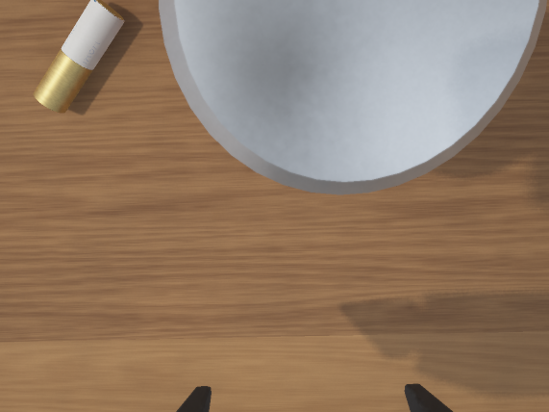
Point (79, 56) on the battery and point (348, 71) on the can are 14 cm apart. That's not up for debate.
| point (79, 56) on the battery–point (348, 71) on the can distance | 14 cm |
